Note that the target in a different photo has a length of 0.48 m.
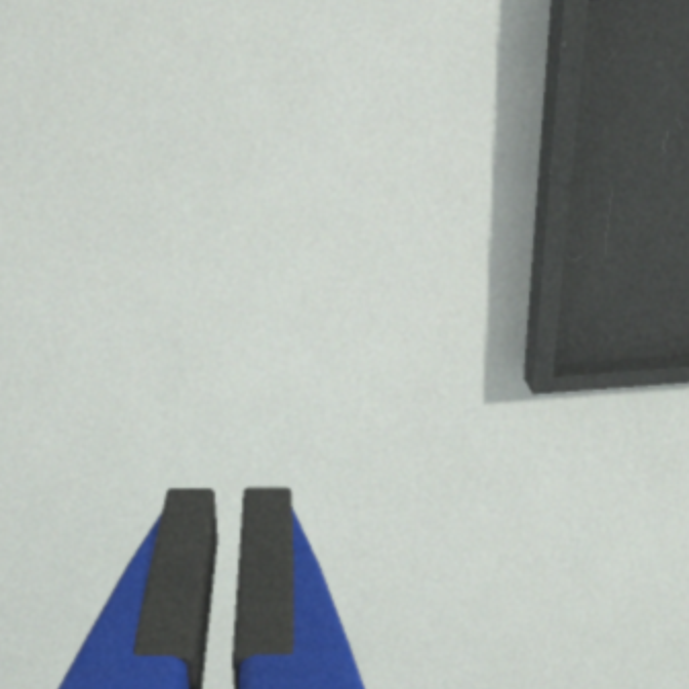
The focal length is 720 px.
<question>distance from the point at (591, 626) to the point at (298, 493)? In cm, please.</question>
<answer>14.7 centimetres</answer>
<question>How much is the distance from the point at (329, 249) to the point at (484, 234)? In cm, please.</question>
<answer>5 centimetres</answer>
